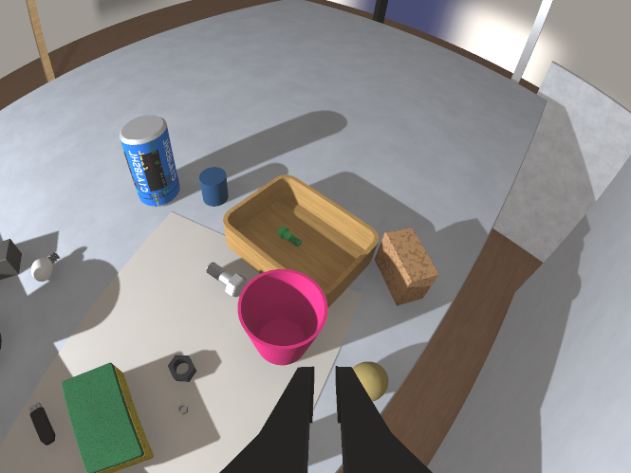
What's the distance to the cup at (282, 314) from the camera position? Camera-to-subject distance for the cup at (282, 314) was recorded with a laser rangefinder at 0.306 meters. 0.306 meters.
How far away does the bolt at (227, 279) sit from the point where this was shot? ~0.316 meters.
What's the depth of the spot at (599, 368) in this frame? ~0.388 meters.
